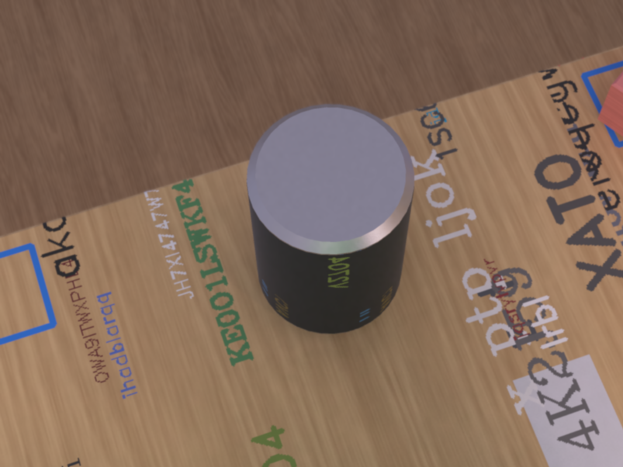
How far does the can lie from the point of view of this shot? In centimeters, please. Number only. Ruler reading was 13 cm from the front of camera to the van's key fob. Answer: 55.2
